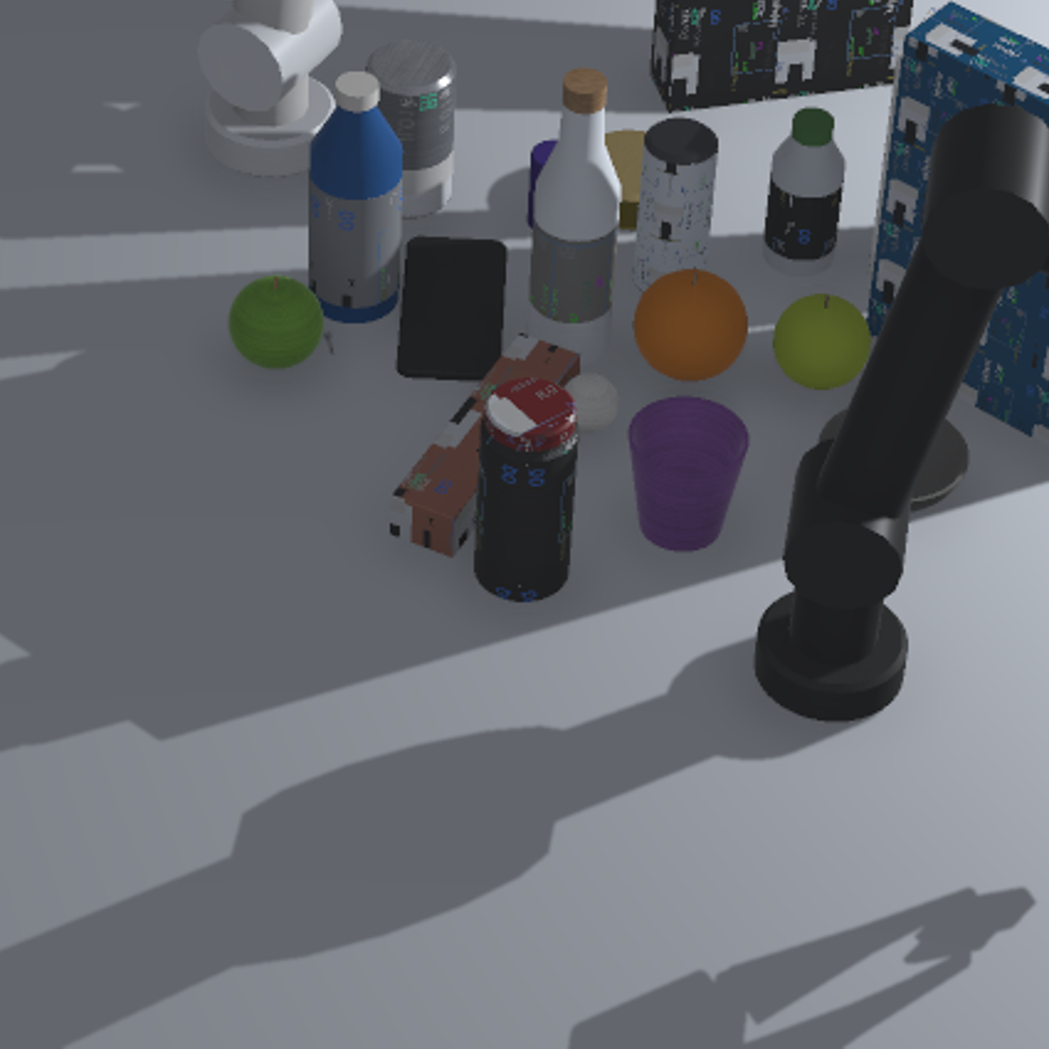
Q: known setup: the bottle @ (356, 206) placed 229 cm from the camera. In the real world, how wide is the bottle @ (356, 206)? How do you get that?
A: Depth = 229.0 cm, as given
Opposite edges: (309, 197), (401, 197)
Apparent size = 401 - 309 = 92 px
Focal length ~ 3870 px
Real size = depth * apparent size / focal length = 229.0 * 92 / 3870 = 5.4 cm
